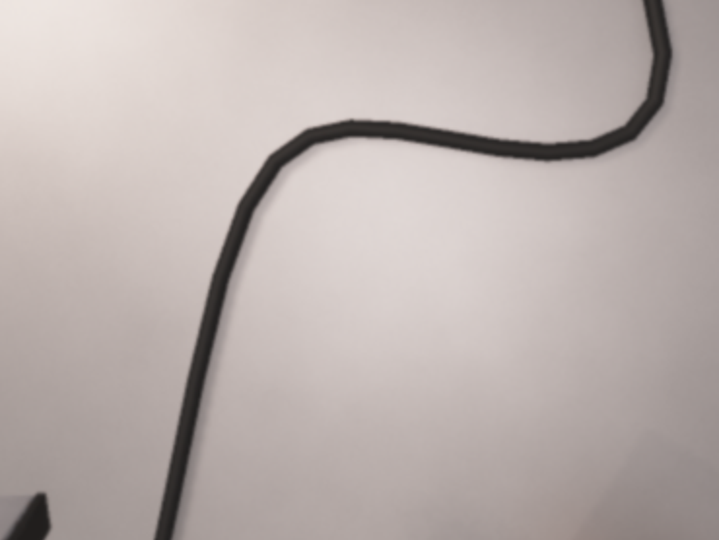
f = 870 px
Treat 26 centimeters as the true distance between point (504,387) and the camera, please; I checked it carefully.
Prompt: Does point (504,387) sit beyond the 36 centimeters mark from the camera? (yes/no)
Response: no

